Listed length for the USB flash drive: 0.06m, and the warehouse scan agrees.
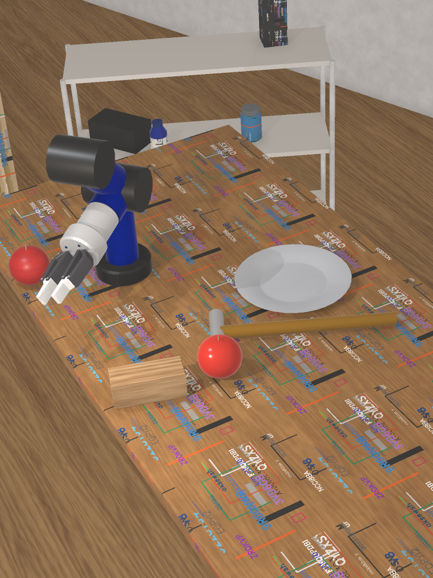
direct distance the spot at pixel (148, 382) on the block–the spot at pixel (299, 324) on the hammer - 0.31m
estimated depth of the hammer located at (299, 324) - 2.08m
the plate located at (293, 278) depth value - 2.23m
